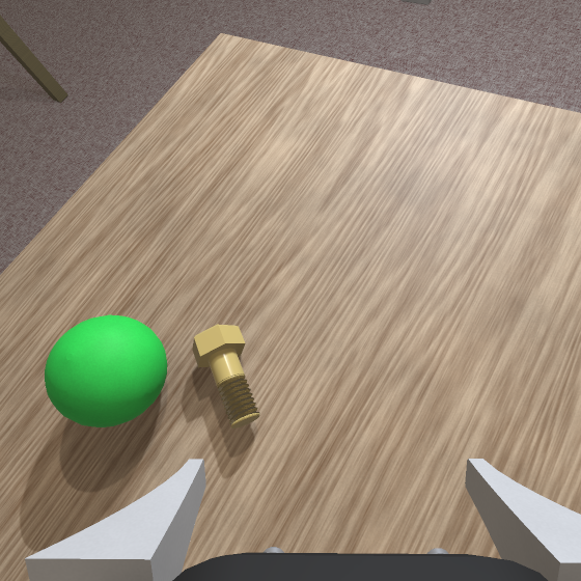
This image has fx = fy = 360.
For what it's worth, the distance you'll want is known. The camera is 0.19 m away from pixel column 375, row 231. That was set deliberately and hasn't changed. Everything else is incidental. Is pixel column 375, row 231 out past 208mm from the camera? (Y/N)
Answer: N
